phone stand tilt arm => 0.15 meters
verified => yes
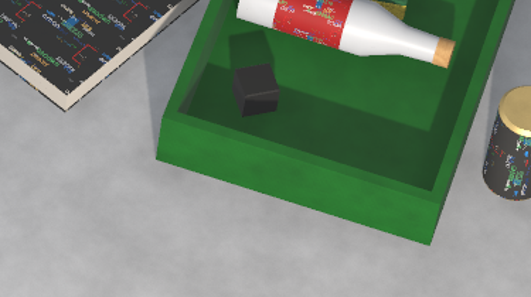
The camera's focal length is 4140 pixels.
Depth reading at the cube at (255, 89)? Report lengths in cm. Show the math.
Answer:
Real span ≈ 4.5 cm
Edge pixels: (234, 93), (276, 86)
Span in the image = √((276 − 234)² + (93 − 86)²) = 43 px
Distance from the camera = focal length × real span / span in the image = 4140 × 4.5 / 43 = 433.3 cm
